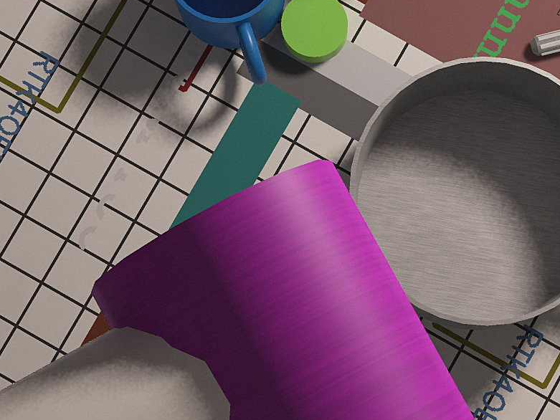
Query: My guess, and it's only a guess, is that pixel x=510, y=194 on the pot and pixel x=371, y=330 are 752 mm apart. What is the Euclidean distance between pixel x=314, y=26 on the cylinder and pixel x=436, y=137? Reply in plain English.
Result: Looks like 111 mm.
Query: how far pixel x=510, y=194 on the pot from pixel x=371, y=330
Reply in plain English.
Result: Around 650 mm.
